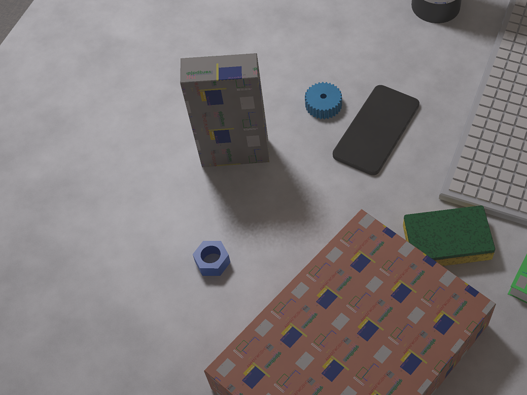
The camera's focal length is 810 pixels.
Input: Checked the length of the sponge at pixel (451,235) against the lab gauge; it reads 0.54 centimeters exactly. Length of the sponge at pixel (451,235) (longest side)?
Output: That 0.54 centimeters doesn't fit this picture. I'd estimate 10.4 centimeters.
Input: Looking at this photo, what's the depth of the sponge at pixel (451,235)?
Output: 101 centimeters.
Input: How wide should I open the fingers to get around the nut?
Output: 3.9 centimeters.
